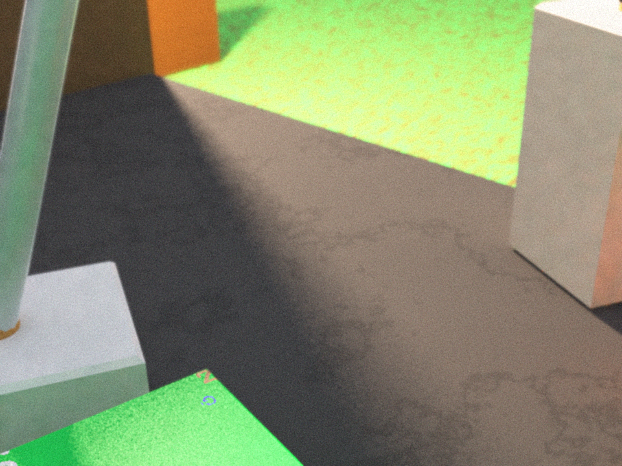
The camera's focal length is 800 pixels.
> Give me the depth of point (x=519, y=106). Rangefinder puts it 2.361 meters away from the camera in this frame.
2.361 meters
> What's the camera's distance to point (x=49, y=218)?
about 0.384 meters
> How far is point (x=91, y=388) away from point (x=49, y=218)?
about 0.169 meters
